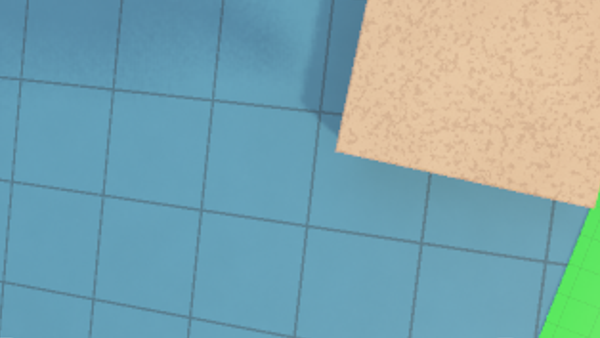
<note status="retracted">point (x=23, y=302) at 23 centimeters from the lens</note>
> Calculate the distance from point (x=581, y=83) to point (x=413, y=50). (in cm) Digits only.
5
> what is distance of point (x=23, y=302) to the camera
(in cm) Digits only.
31
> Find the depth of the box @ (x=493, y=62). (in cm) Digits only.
23
